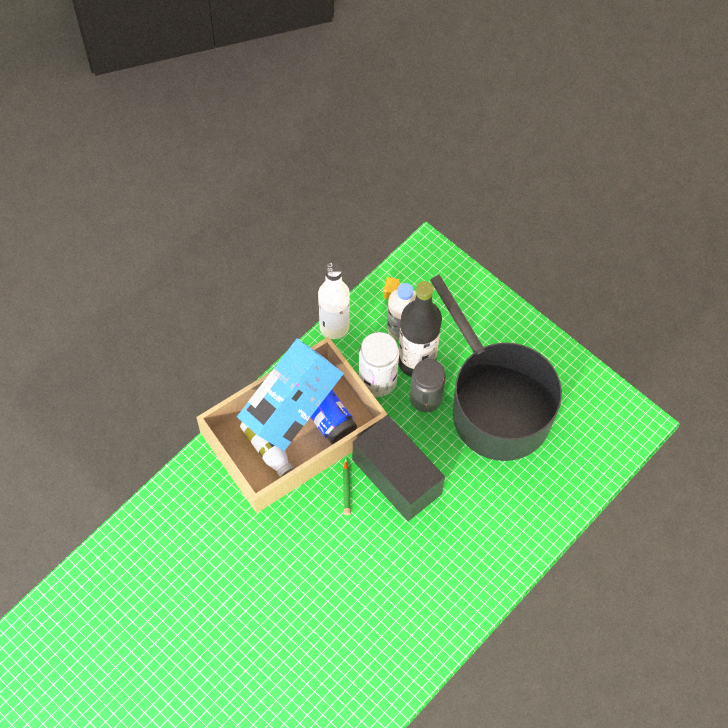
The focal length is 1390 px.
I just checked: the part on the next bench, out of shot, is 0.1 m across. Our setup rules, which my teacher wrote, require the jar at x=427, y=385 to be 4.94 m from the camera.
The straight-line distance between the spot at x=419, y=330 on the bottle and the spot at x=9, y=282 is 1.7 m.
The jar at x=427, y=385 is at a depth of 2.6 m.
